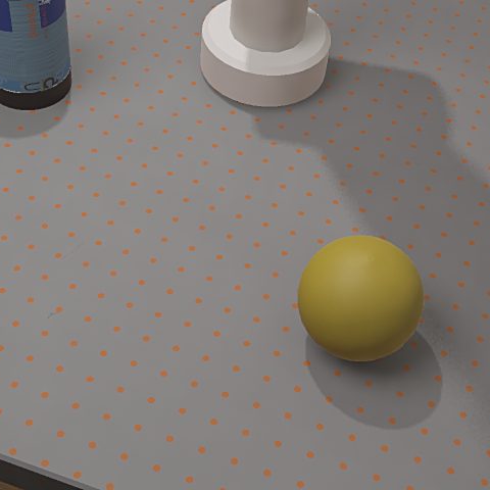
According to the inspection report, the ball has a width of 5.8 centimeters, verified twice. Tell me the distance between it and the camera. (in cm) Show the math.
Actual size ~ 5.8 cm (given)
Opposite edges: (297, 298), (423, 298)
Apparent size = 423 - 297 = 126 px
Focal length ~ 970 px
Distance = focal length * actual size / apparent size = 970 * 5.8 / 126 = 44.7 cm
